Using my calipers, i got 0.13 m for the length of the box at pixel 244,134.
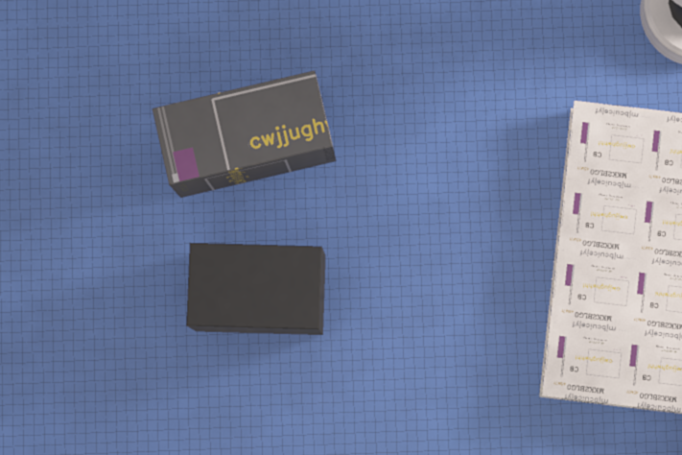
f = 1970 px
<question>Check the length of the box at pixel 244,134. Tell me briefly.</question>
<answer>You said it's 0.13 m.</answer>
